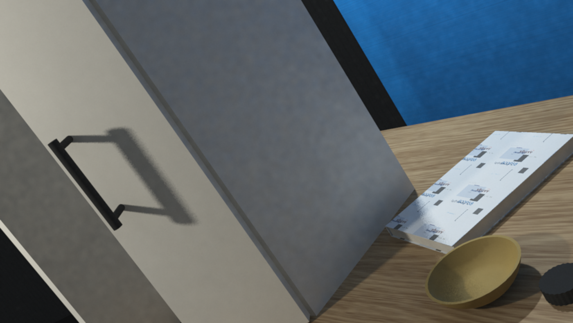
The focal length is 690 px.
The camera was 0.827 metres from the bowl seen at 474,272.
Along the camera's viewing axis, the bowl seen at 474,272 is 0.827 metres out.
